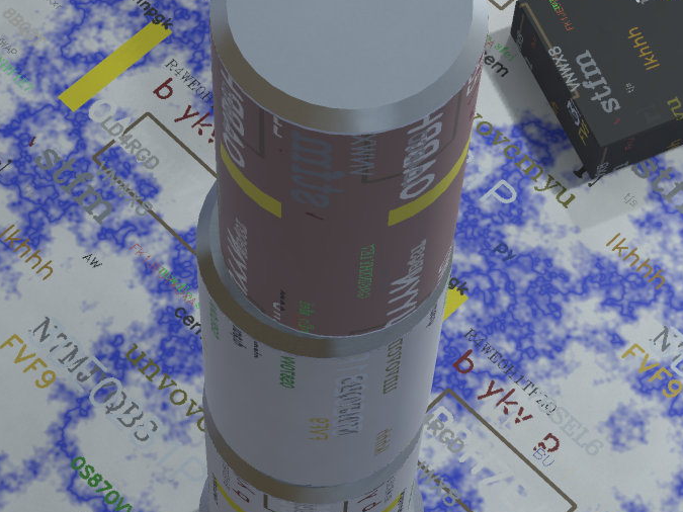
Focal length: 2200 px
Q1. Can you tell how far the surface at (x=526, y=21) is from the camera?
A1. 38.3 inches

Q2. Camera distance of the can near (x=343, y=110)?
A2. 19.8 inches

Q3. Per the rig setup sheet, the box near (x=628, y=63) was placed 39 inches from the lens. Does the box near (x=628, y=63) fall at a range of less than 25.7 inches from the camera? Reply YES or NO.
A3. NO

